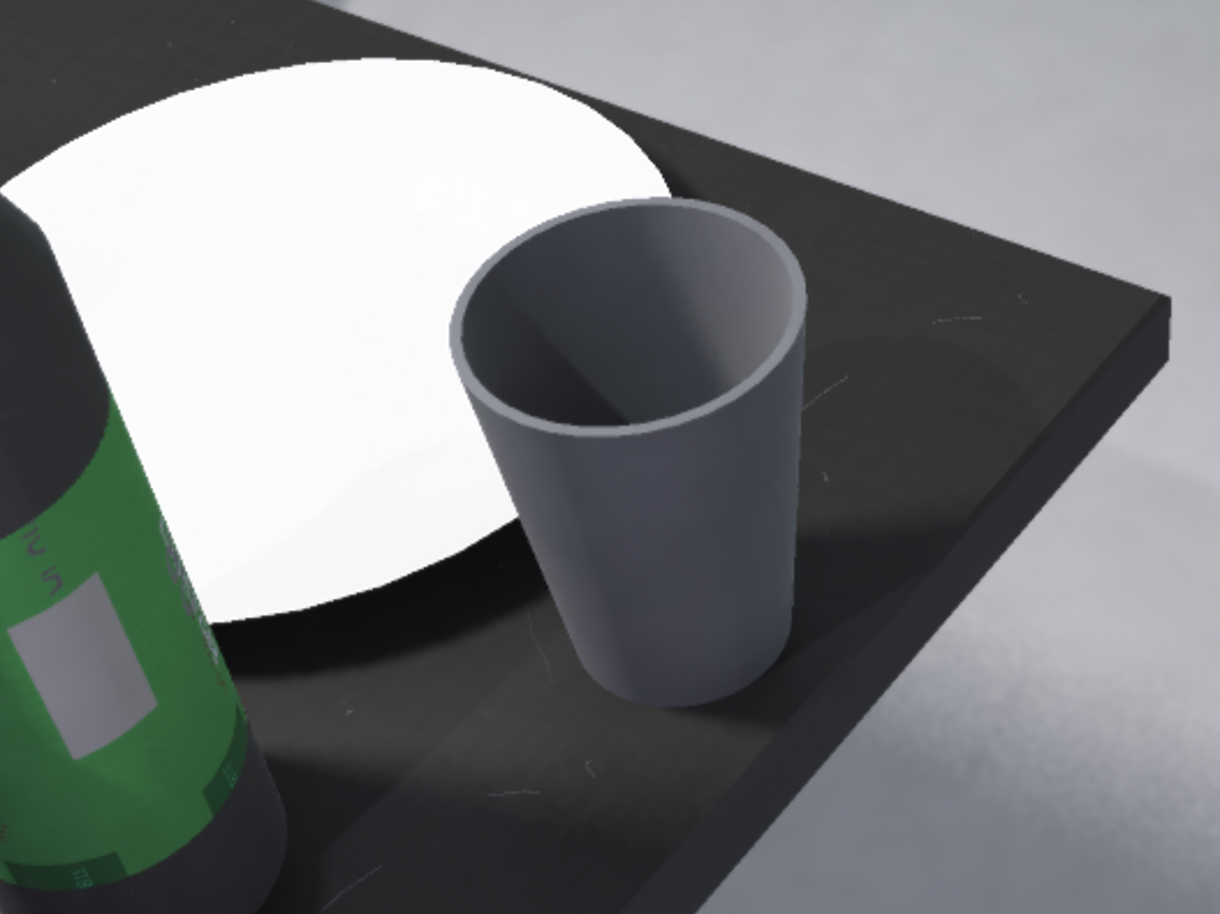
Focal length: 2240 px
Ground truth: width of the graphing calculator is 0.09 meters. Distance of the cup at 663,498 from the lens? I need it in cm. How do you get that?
Physical size: about 7.2 cm
Edge pixels: (491, 452), (797, 452)
Apparent size = 797 - 491 = 306 px
Depth = focal length * physical size / apparent size = 2240 * 7.2 / 306 = 52.7 cm
